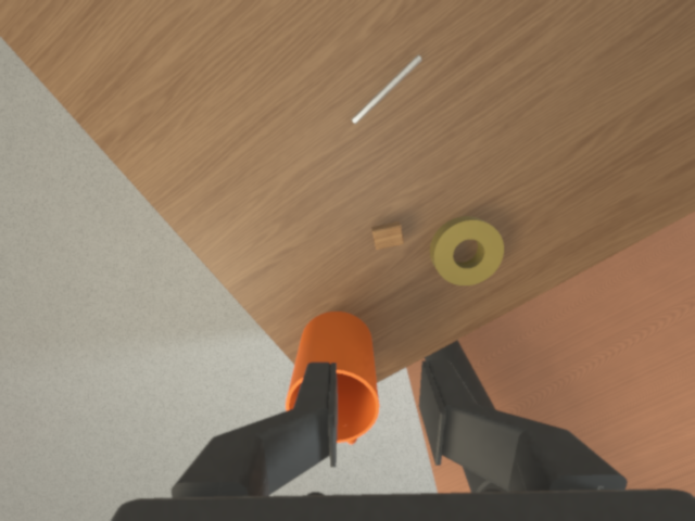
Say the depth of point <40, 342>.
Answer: 1.301 m
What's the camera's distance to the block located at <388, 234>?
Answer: 0.323 m
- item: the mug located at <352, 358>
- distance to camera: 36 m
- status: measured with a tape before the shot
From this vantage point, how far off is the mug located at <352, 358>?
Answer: It looks closer to 0.299 m, so I'd double-check that 36 m.
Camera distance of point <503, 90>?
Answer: 0.296 m
